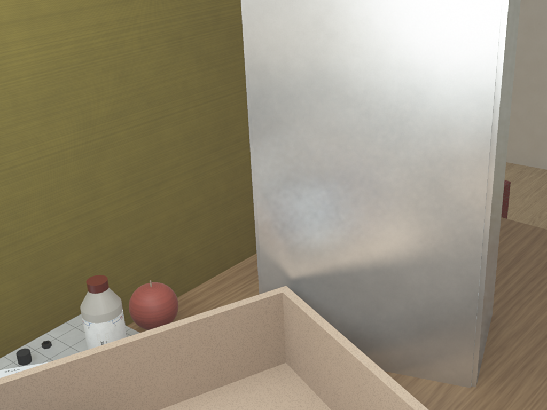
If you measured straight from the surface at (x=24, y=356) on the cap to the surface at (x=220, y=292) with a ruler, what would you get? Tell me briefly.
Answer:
I'd say 0.331m.
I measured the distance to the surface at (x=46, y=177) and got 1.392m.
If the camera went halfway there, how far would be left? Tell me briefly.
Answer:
It works out to 0.696m.
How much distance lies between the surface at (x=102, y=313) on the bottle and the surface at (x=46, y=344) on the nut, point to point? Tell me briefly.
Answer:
I get 0.147m.
